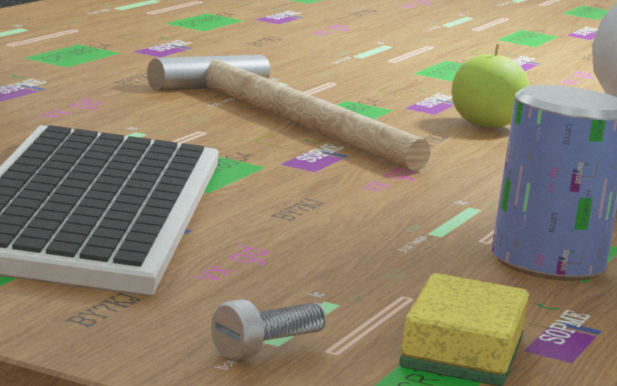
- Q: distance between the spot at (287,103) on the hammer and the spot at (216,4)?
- 530 mm
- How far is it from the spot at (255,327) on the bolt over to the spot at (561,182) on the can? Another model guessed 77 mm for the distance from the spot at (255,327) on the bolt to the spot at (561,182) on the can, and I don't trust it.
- 278 mm
